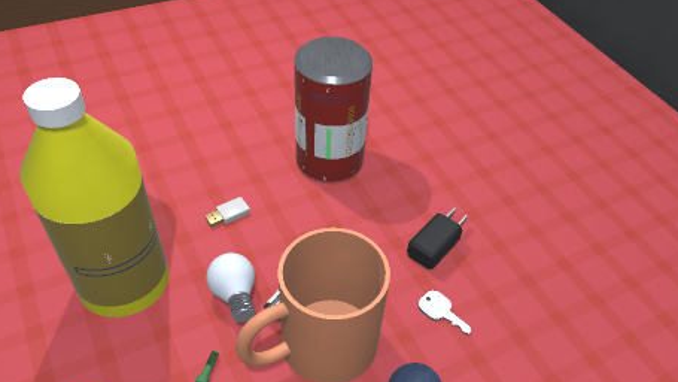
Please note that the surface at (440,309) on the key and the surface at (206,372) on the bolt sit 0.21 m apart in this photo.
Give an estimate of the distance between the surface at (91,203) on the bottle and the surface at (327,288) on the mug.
It comes to 0.205 m.
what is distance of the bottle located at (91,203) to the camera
That's 0.434 m.
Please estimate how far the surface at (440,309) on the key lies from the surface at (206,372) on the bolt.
Straight line: 0.21 m.
